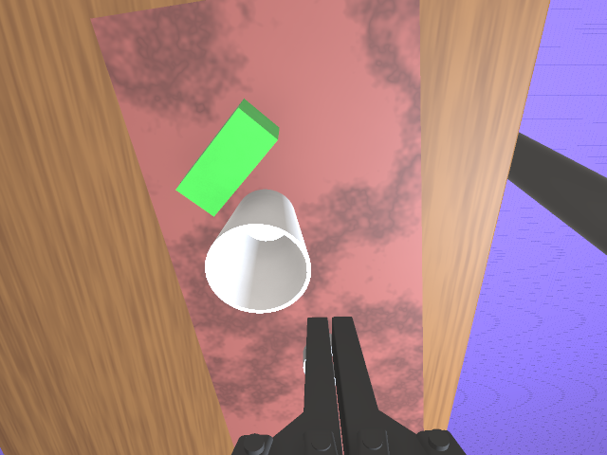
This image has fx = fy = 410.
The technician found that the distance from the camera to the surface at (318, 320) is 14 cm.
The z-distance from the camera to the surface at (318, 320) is 14 cm.
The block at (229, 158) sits 32.3 cm from the camera.
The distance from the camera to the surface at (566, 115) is 123.3 cm.
